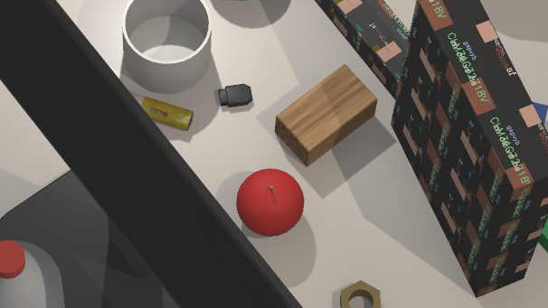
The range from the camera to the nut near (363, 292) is 8 feet.
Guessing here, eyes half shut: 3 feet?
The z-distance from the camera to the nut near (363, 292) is 8 feet.
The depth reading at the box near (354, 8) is 8 feet.
